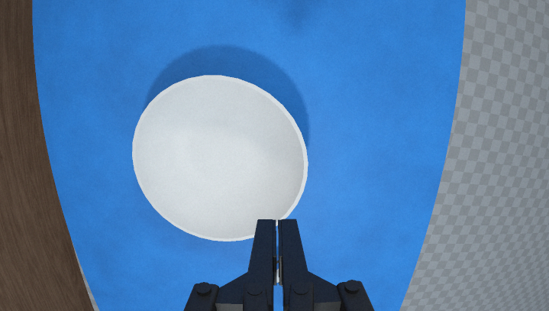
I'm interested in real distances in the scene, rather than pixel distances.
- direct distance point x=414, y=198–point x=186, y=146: 22 cm.
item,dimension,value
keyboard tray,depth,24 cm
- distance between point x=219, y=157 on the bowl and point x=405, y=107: 16 cm.
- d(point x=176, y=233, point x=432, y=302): 32 cm.
